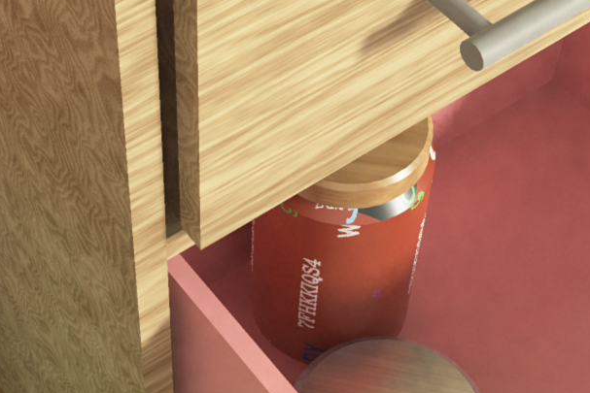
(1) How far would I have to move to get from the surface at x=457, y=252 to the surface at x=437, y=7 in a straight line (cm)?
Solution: 24.3 cm
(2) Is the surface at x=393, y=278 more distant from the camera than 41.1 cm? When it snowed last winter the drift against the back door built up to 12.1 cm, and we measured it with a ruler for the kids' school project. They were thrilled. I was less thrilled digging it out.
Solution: yes
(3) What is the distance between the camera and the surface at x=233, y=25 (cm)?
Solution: 41 cm
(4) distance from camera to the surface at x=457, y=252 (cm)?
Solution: 68.7 cm
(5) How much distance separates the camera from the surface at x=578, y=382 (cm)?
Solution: 64.7 cm
